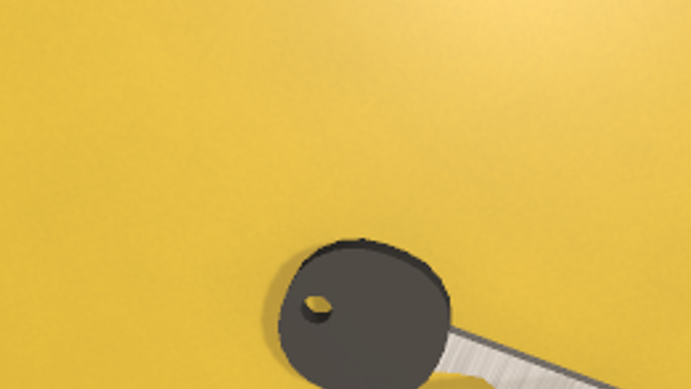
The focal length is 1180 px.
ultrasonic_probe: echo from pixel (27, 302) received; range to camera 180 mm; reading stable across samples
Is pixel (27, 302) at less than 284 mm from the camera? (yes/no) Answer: yes
